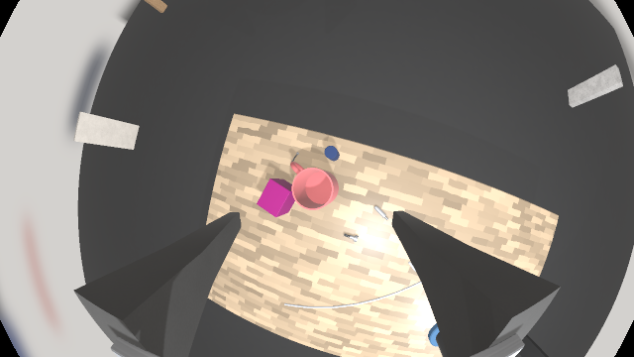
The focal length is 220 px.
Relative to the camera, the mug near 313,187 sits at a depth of 49 cm.
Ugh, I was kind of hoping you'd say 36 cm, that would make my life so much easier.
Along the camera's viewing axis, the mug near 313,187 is 49 cm out.
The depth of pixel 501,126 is 105 cm.
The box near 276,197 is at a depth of 43 cm.
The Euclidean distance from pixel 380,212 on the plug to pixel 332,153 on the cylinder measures 17 cm.
